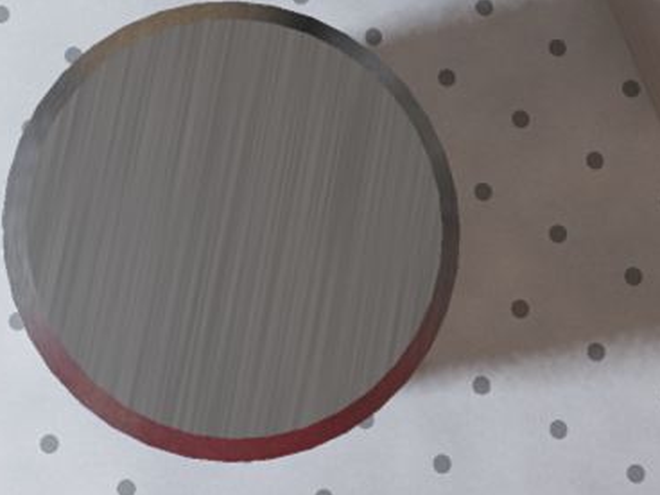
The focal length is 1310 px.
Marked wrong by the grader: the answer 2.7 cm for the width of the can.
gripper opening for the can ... 7.3 cm
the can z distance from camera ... 20.7 cm
